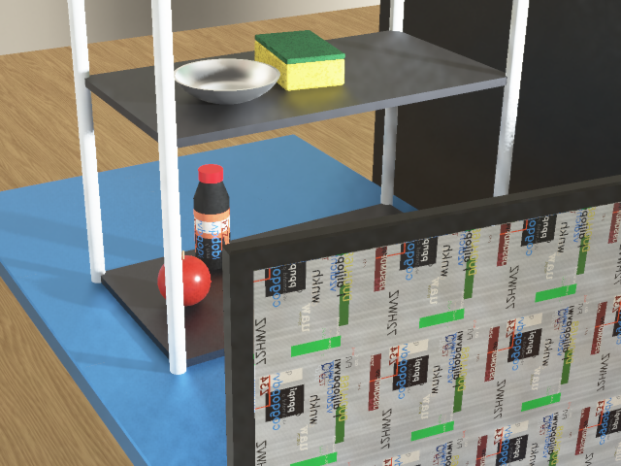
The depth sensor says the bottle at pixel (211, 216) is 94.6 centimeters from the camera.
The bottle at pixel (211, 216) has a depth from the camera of 94.6 centimeters.
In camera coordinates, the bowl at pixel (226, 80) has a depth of 86 centimeters.
